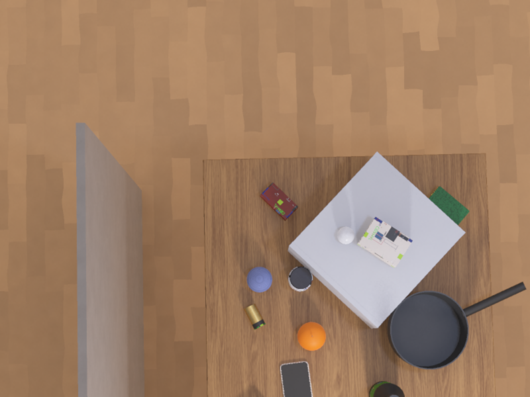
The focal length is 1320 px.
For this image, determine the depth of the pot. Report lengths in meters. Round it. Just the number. 3.5
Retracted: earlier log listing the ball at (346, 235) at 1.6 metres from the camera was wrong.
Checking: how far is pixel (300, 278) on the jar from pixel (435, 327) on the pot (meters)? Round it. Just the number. 0.4
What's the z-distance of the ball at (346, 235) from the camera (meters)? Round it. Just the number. 3.2
